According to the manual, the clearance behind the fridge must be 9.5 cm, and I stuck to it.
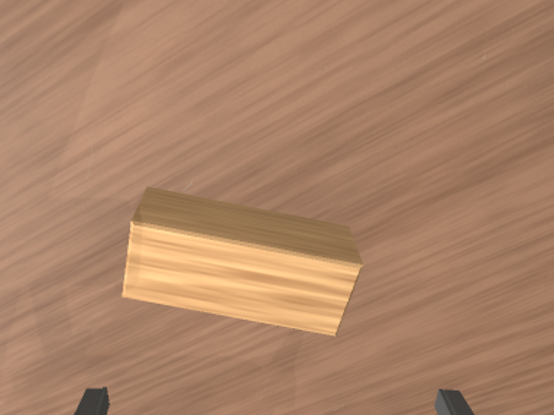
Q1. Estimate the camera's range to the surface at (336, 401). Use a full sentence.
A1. In camera coordinates, the surface at (336, 401) has a depth of 28.8 cm.

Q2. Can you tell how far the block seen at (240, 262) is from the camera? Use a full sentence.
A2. The depth at the block seen at (240, 262) is 20.3 cm.

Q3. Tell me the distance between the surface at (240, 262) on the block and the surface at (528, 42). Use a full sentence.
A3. From the surface at (240, 262) on the block to the surface at (528, 42) it is 14.2 cm.

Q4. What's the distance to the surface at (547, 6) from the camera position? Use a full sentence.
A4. The z-distance from the camera to the surface at (547, 6) is 20.3 cm.

